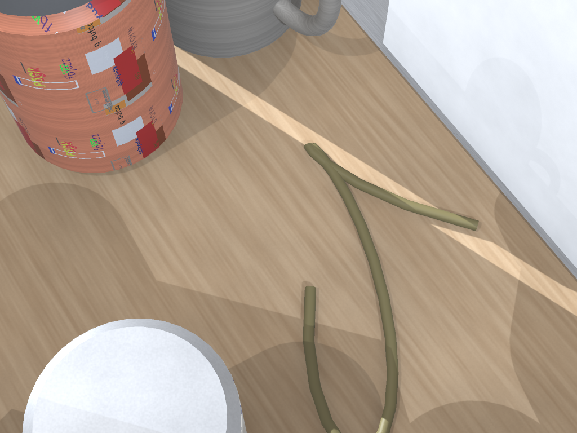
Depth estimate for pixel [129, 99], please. 39.8 cm
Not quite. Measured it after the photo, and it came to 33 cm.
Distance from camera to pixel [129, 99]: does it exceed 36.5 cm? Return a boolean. false
